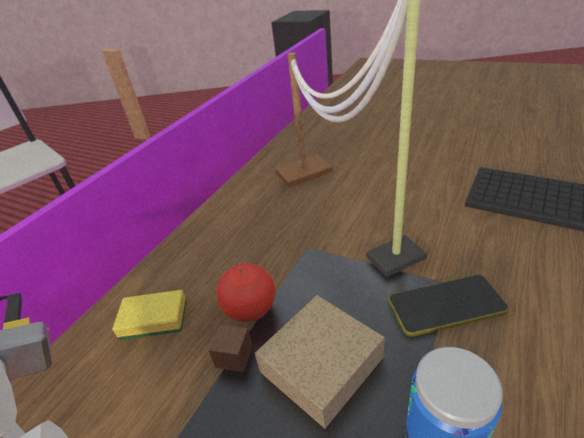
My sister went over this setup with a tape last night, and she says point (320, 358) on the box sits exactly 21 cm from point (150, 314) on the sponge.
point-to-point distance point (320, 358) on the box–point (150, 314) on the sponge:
21 cm
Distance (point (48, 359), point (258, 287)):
20 cm
